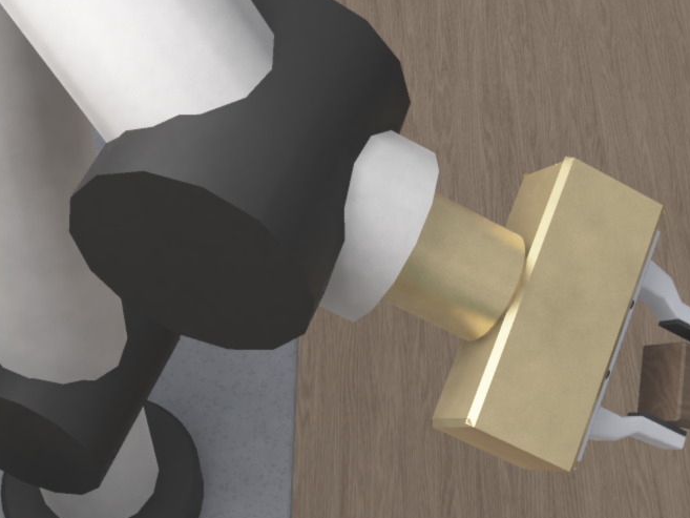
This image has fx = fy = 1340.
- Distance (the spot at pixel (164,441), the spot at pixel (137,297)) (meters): 0.42
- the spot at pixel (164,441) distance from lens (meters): 0.97
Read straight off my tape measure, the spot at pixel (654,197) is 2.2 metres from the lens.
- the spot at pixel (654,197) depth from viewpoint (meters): 2.2
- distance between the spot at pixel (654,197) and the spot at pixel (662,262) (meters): 0.14
